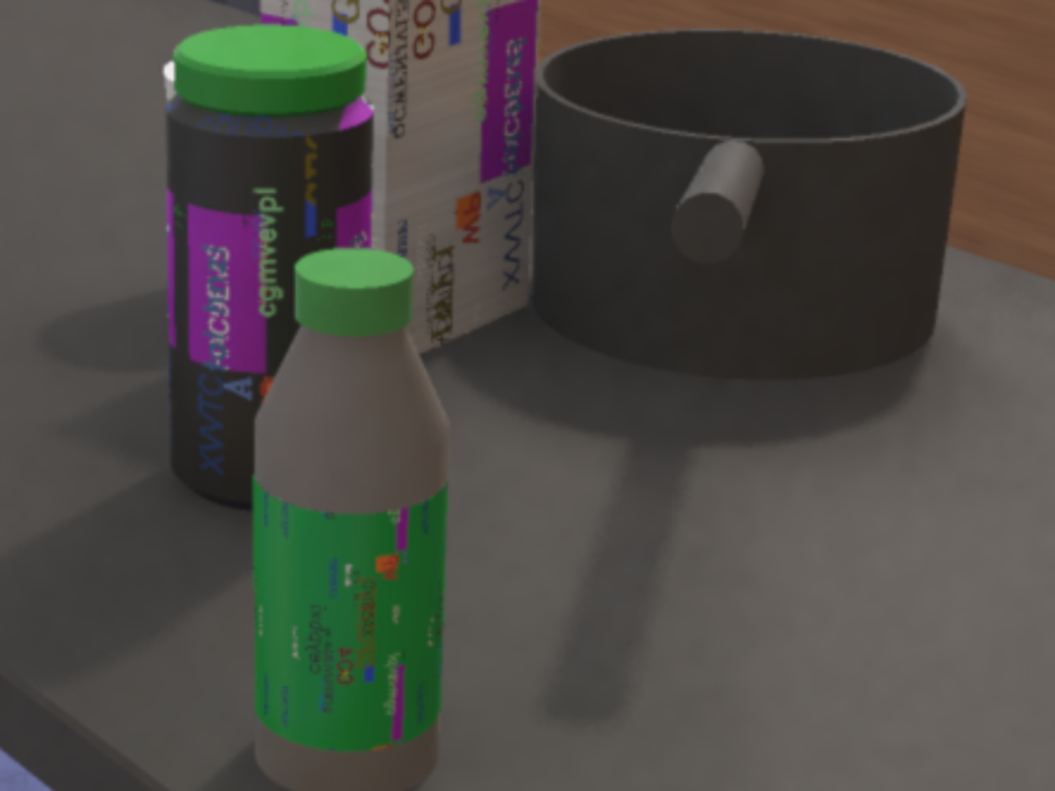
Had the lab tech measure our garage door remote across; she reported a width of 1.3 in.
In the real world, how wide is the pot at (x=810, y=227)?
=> 6.3 in
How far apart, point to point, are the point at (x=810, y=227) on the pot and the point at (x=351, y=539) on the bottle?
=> 13.7 in
